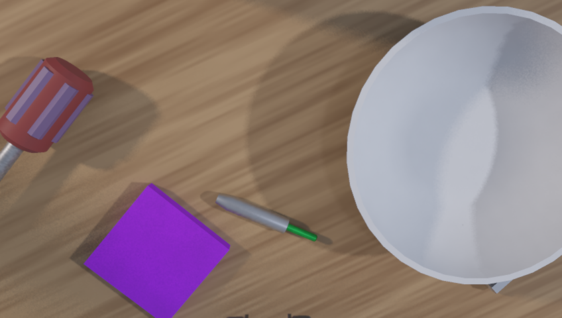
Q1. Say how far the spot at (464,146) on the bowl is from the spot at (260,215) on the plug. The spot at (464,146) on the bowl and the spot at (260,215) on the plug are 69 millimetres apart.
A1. The vector from the spot at (464,146) on the bowl to the spot at (260,215) on the plug has a length of 69 millimetres.

